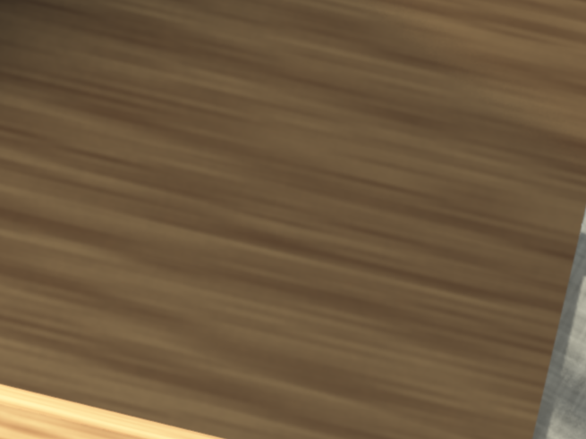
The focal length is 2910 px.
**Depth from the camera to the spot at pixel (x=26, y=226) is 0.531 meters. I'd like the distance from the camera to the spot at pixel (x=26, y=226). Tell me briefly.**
It's 0.531 meters.

